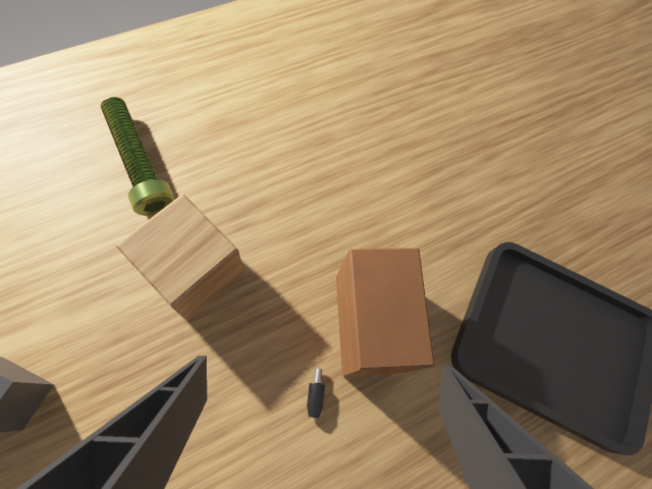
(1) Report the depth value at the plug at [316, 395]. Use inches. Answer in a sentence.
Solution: The camera sees the plug at [316, 395] at a depth of 11.9 inches.
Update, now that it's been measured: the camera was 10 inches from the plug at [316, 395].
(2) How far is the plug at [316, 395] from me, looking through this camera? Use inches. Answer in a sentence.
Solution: The range from the camera to the plug at [316, 395] is 10 inches.
